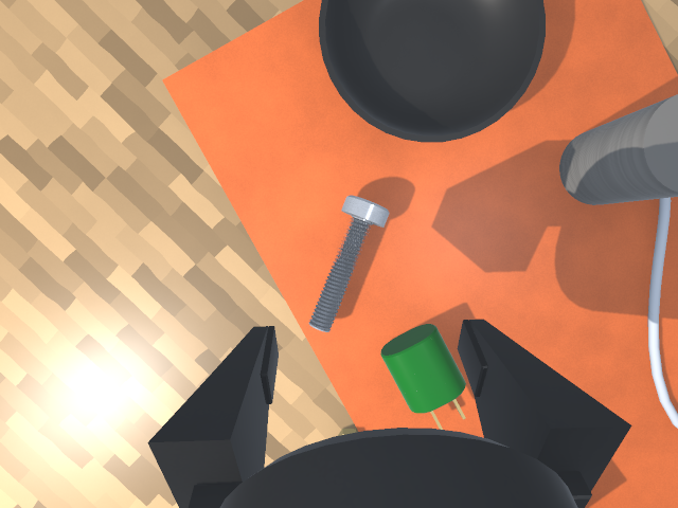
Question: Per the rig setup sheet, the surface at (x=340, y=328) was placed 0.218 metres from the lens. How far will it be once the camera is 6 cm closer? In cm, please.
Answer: 15.8 cm

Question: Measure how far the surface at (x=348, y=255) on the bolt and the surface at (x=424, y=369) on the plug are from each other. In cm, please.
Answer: Around 6.5 cm

